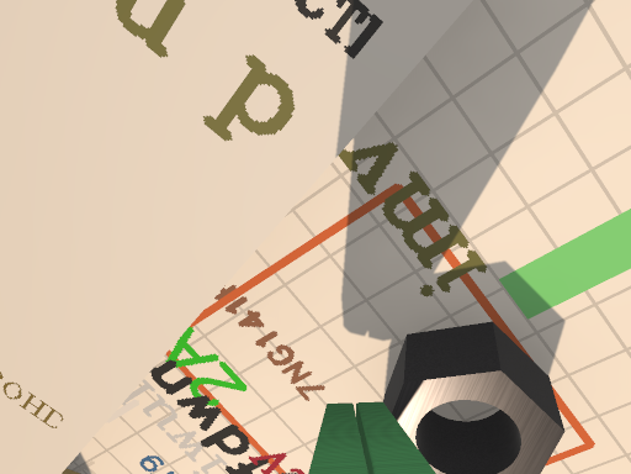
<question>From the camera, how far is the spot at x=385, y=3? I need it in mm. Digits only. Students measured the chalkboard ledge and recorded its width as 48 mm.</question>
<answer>70</answer>
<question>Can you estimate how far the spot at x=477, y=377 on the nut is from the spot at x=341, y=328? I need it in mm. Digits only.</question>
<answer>33</answer>
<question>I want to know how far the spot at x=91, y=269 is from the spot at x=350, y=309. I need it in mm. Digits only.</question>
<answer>57</answer>
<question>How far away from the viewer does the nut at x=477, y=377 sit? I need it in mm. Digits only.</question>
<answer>110</answer>
